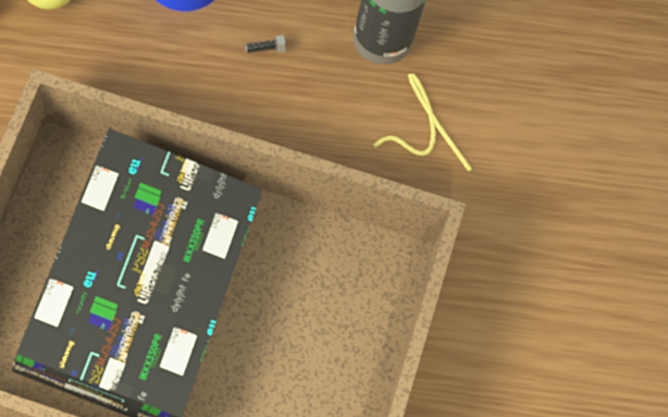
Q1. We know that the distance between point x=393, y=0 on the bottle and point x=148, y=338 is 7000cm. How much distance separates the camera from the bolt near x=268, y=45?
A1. 140cm.

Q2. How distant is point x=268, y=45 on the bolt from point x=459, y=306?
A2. 31cm.

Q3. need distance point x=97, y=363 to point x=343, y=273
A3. 25cm.

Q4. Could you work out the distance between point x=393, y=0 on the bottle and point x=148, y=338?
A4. 7000cm can't be right. It looks like about 38cm.

